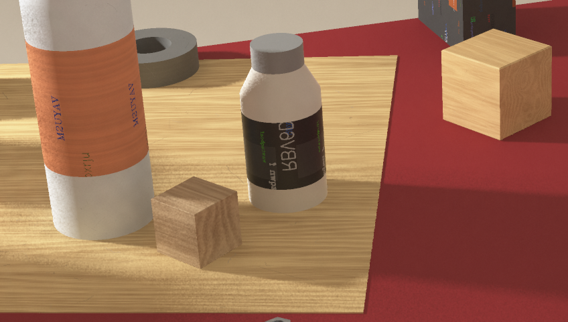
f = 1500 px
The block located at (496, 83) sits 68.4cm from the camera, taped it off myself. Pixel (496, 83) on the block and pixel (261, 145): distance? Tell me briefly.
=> Straight line: 12.1cm.
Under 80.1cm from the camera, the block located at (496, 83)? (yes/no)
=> yes
